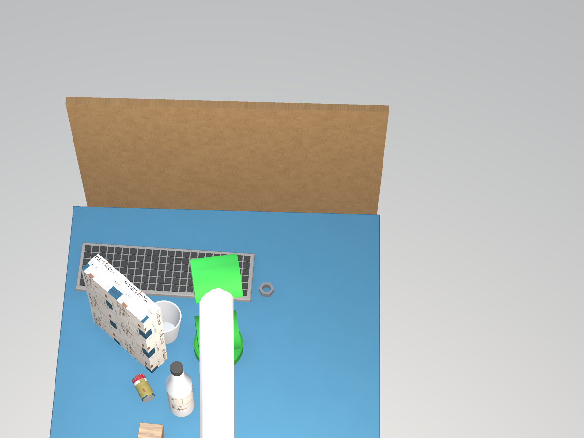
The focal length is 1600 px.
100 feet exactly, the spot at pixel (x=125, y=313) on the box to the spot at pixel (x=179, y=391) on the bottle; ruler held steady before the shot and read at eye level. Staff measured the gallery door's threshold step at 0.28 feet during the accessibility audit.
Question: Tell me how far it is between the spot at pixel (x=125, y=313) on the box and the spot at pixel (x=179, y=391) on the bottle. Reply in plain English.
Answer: I think there's been a mix-up: it looks like 0.7 feet, not 100 feet.

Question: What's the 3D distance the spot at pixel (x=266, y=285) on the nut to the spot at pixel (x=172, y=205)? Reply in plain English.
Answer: Estimated: 1.8 feet.

